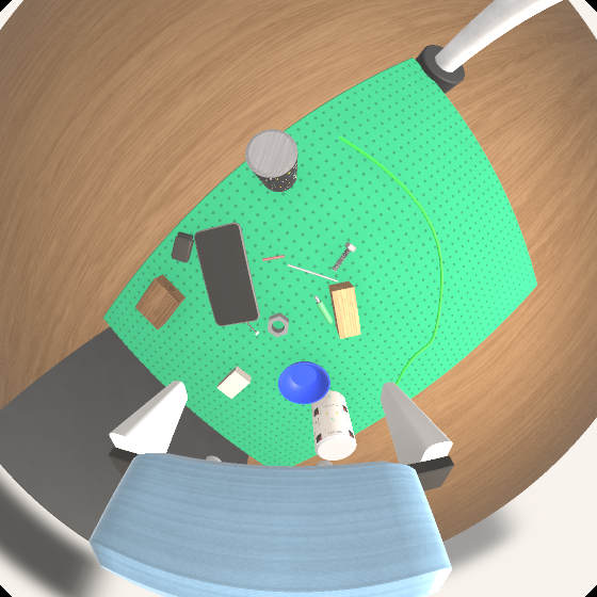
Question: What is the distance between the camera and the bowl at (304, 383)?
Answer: Depth: 450 millimetres.

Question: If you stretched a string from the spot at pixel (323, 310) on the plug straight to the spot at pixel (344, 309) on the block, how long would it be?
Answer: Somewhere around 41 millimetres.

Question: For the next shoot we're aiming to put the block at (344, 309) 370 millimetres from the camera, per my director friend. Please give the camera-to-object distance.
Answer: About 374 millimetres from the camera.

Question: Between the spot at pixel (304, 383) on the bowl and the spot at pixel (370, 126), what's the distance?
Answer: About 450 millimetres.

